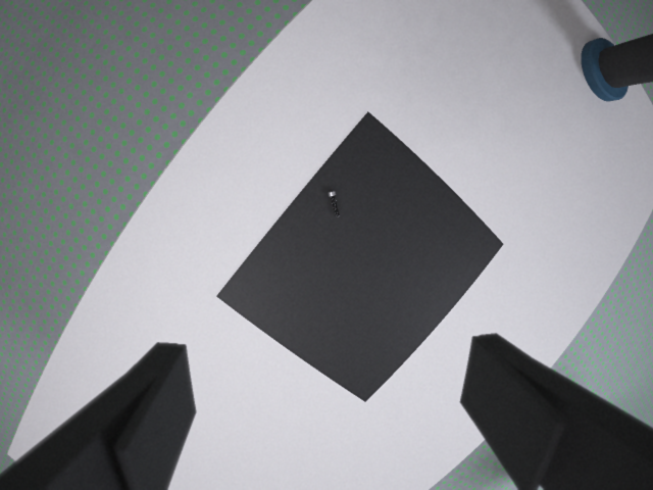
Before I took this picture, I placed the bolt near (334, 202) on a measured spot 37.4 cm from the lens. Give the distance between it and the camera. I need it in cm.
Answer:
37.4 cm
